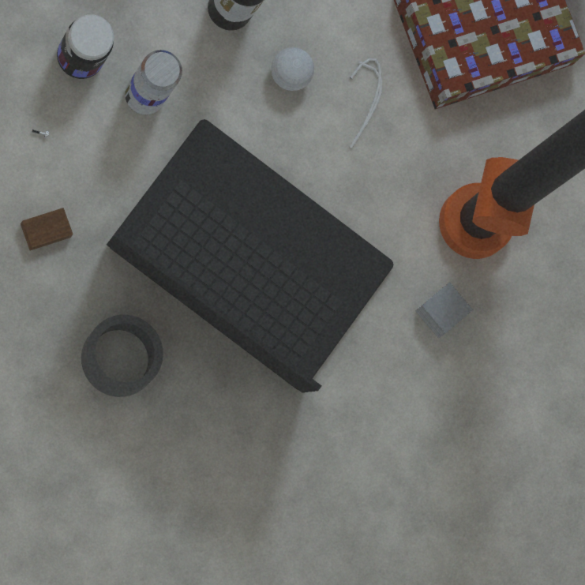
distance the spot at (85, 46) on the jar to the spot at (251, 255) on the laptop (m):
0.35
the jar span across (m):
0.06
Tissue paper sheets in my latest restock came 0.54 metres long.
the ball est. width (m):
0.06
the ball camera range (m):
4.26
